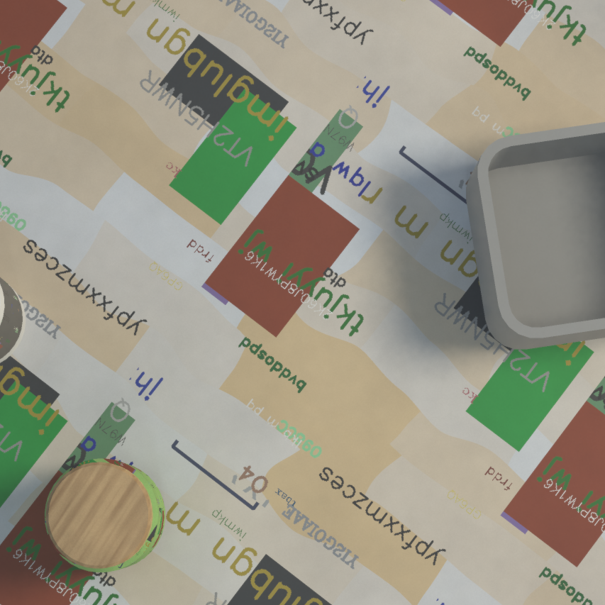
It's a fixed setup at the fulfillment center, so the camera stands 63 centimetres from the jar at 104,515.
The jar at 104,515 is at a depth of 63 centimetres.
